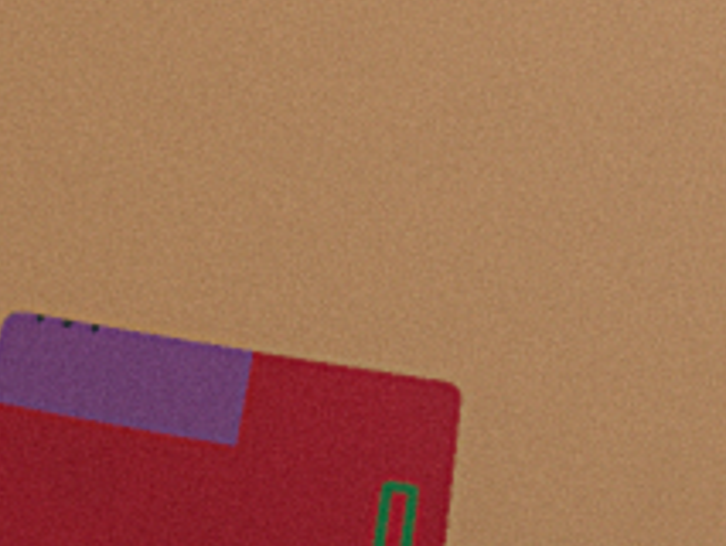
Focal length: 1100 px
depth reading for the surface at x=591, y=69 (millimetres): 237
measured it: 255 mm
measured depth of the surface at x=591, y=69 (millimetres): 255
